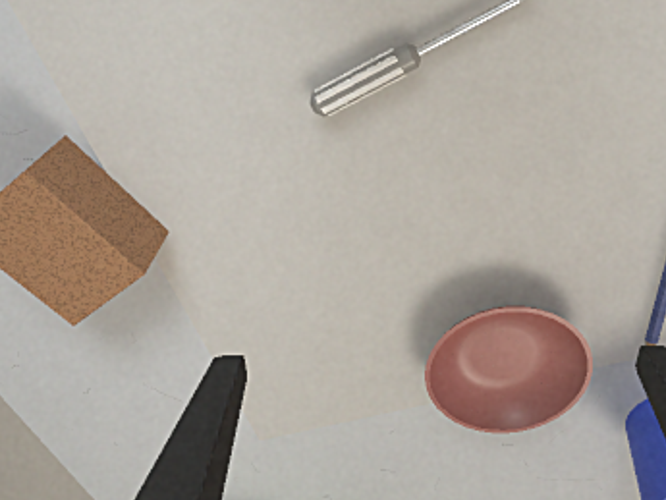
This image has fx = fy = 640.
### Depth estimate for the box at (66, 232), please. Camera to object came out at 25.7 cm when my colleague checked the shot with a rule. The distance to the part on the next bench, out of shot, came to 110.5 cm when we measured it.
25.7 cm.

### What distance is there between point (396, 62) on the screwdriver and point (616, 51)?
8.5 cm.

